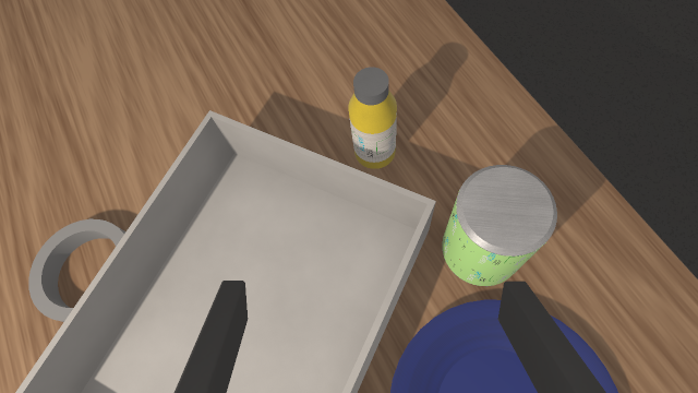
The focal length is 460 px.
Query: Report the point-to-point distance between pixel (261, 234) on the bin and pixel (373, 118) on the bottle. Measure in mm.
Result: 165 mm
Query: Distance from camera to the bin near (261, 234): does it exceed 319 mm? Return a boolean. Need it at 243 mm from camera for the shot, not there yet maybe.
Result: True
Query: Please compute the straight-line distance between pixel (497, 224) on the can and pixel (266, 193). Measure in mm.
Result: 245 mm
